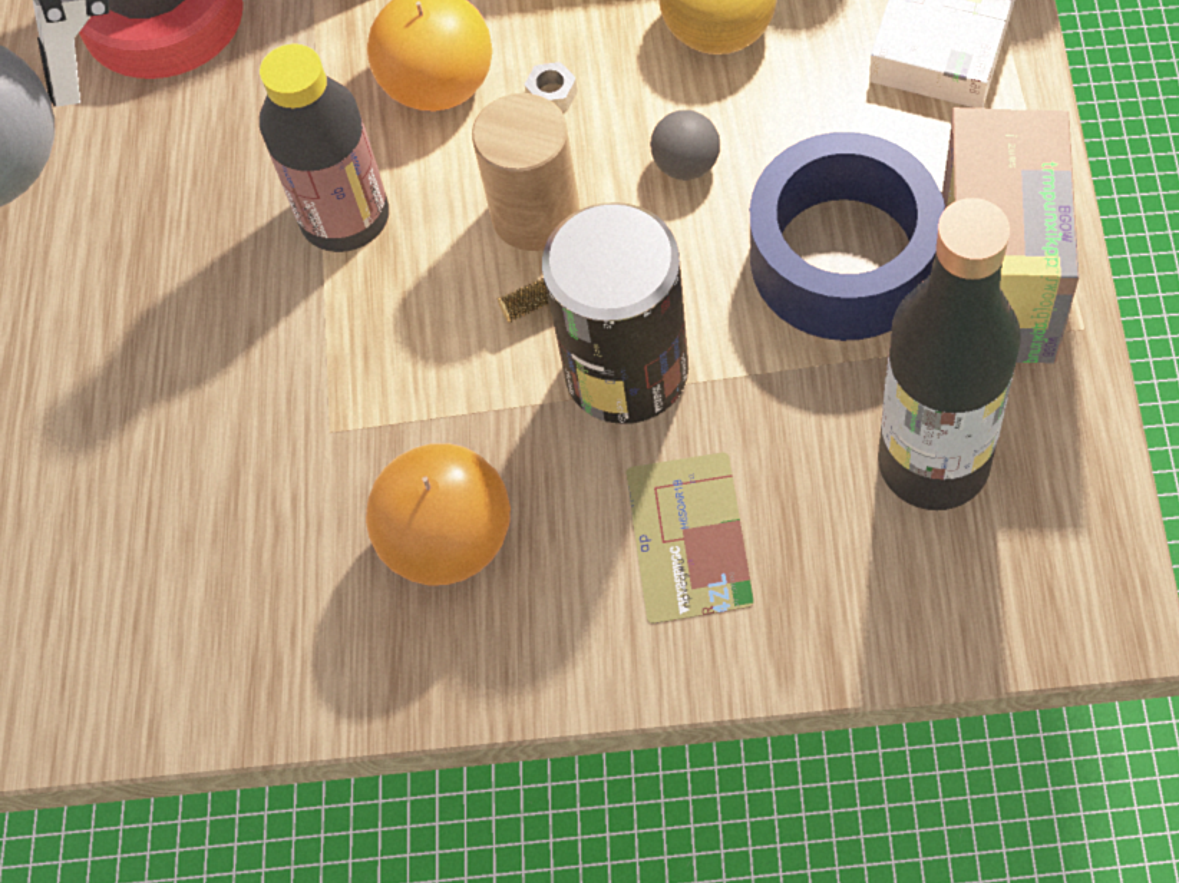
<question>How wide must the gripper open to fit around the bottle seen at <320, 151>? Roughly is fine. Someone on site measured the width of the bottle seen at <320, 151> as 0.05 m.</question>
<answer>0.05 m.</answer>
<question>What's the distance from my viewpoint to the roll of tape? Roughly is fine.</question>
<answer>~1.11 m.</answer>
